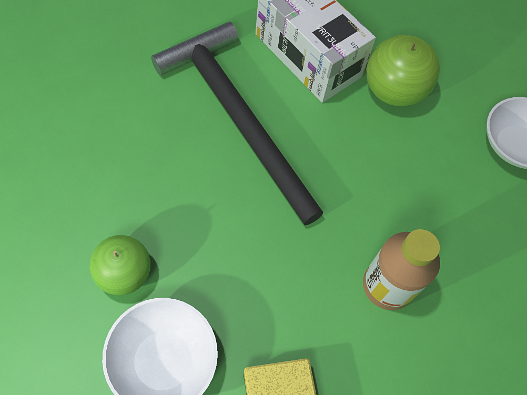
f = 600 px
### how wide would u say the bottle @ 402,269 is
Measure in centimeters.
About 5.2 cm

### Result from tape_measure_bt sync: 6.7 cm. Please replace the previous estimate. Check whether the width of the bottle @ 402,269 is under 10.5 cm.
Yes

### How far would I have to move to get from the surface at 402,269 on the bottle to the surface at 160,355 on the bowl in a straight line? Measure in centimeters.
About 32.3 cm

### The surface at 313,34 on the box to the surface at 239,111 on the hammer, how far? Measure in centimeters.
About 15.7 cm

